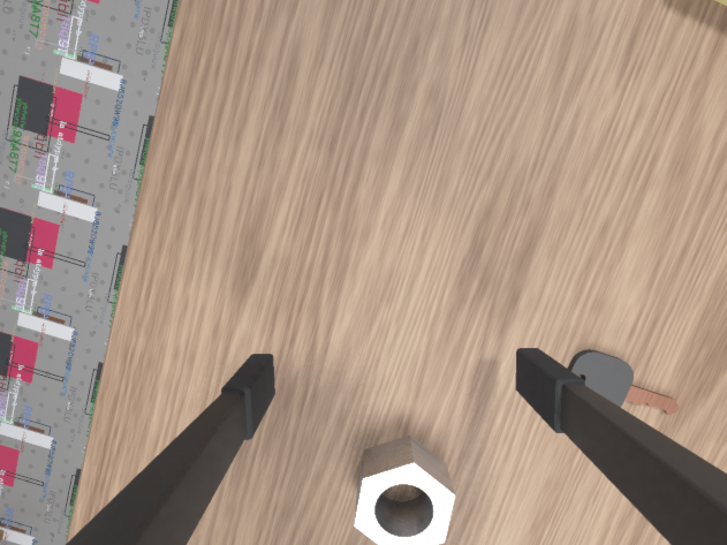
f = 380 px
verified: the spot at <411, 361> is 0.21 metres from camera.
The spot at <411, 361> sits 0.21 metres from the camera.
